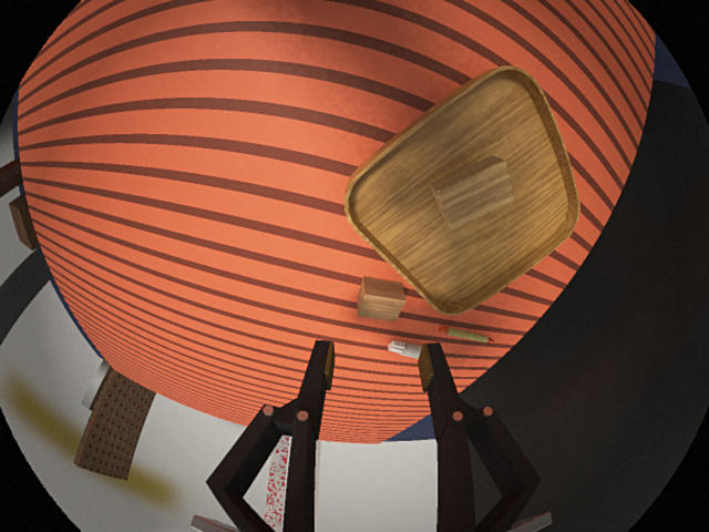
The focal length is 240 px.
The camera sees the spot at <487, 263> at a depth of 19.1 centimetres.
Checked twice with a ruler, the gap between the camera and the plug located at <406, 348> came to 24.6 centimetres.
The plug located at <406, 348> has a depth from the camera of 24.6 centimetres.
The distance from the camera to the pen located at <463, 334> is 24.2 centimetres.
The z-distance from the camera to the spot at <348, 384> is 31.9 centimetres.
